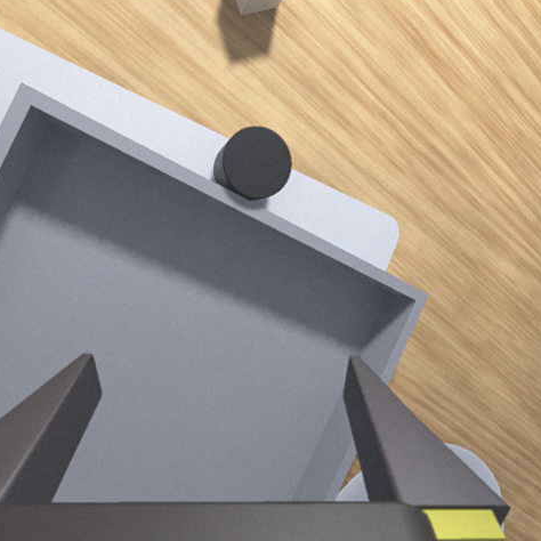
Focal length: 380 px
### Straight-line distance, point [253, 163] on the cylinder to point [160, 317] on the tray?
0.112 m

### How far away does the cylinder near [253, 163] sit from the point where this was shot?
0.205 m

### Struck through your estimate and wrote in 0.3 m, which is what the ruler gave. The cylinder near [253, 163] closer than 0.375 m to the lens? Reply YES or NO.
YES

